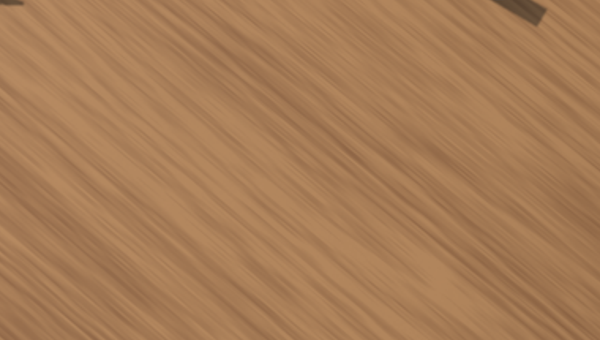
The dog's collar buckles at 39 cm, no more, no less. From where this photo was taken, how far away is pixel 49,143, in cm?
23.1 cm
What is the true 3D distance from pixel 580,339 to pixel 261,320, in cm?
7.1 cm
